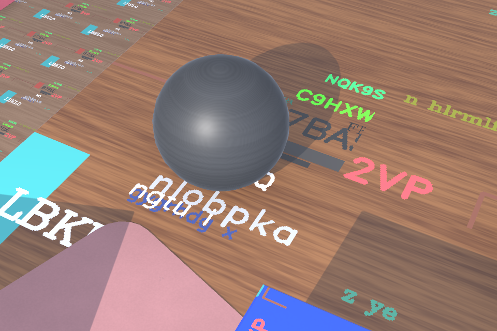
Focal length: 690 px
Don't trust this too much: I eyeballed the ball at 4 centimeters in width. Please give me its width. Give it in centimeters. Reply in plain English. Just about 5.4 centimeters.
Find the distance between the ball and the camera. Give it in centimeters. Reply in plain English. That's 26 centimeters.
